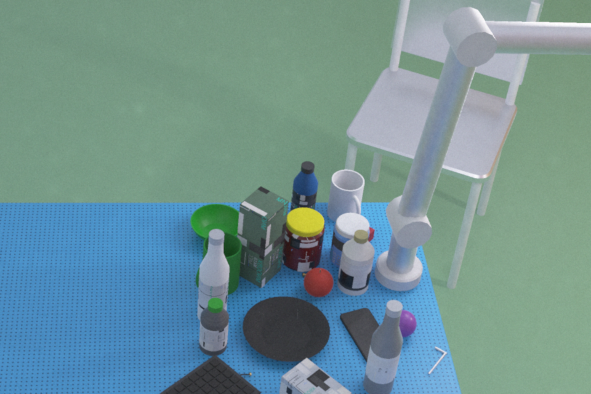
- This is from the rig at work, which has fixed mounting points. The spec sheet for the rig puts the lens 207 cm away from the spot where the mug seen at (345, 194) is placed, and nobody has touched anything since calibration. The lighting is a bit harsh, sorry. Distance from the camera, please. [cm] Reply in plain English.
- Based on your figure, 207 cm.
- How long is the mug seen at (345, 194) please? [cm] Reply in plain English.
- 8 cm end to end.
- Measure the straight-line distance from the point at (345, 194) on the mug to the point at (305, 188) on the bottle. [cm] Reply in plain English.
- It comes to 8 cm.
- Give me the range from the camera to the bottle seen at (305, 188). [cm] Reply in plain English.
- The depth is 204 cm.
